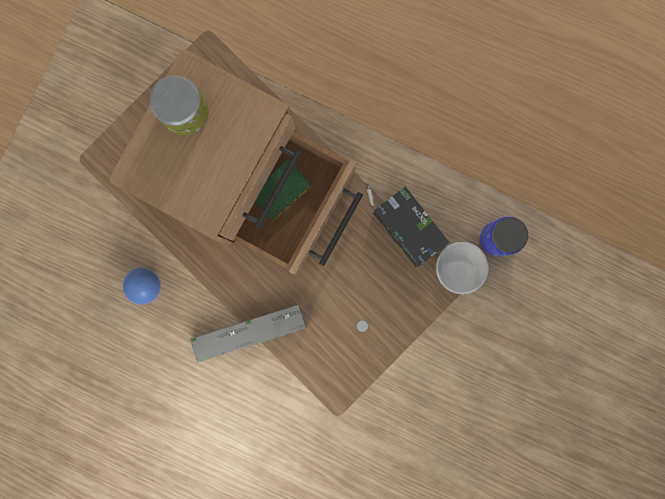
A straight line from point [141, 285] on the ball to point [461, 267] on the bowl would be 0.58 meters long.
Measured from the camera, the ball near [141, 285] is 1.77 meters away.
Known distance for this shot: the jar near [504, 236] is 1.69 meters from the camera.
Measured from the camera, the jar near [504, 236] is 1.69 meters away.
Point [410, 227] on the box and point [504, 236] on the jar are 0.17 meters apart.
